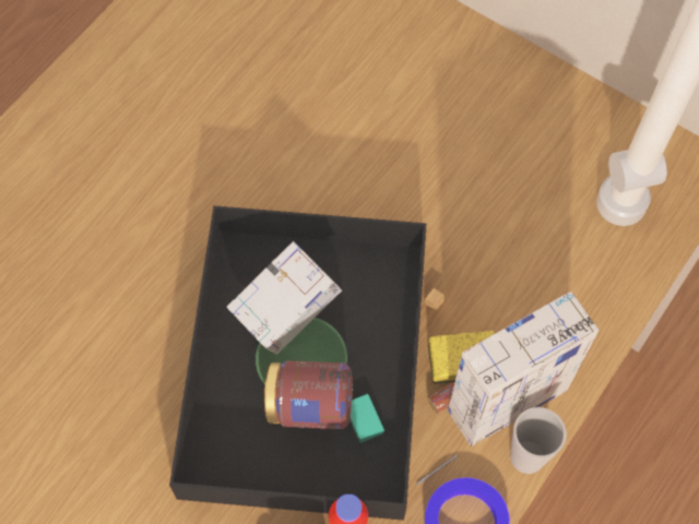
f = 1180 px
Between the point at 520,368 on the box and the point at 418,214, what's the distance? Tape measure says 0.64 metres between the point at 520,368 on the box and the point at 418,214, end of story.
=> 0.64 metres.
